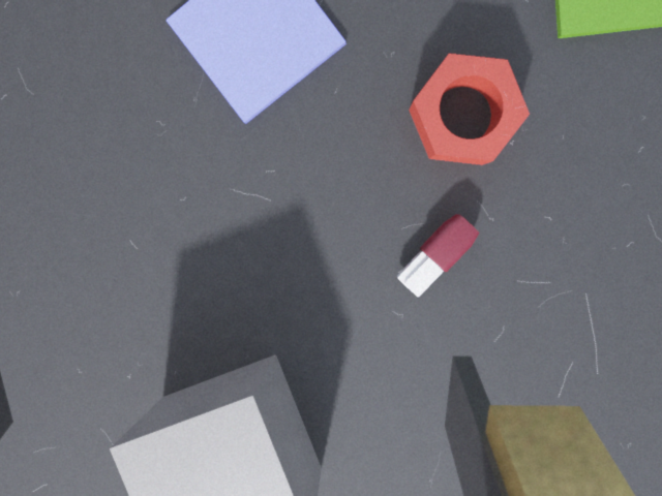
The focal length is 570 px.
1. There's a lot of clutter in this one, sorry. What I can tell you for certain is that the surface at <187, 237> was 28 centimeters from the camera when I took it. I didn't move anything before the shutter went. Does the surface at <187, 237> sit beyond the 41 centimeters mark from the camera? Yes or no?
no
